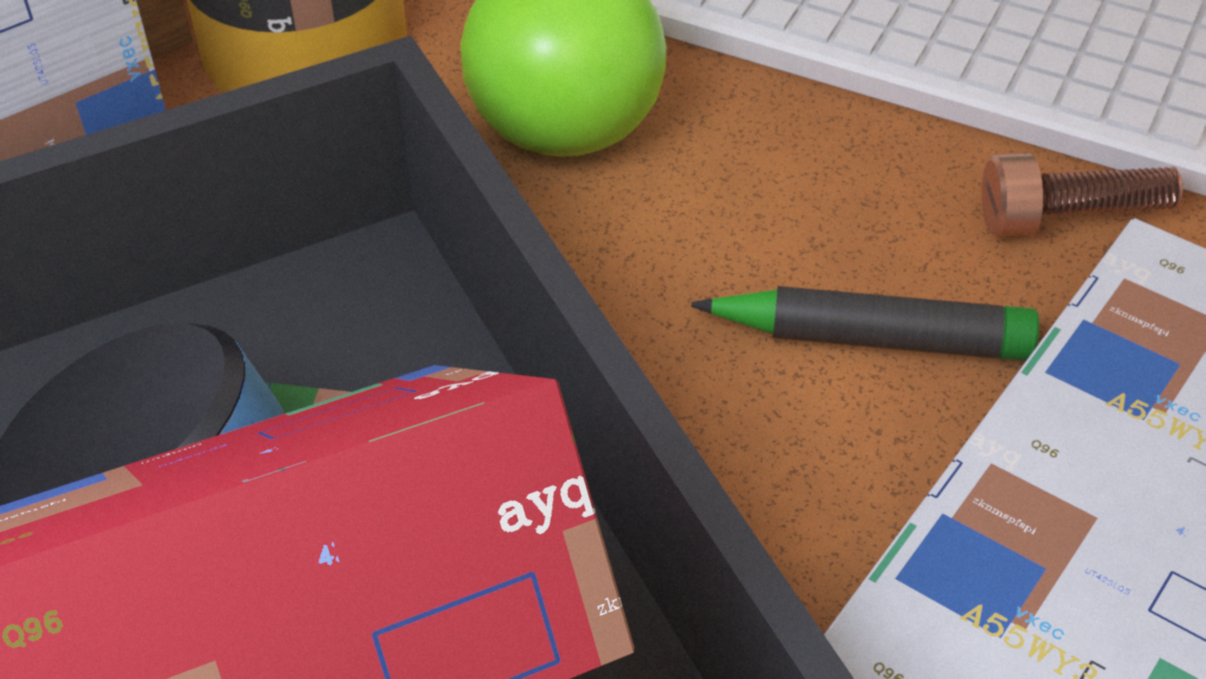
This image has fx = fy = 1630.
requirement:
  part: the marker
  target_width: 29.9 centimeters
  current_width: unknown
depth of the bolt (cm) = 59.5
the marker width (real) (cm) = 1.8
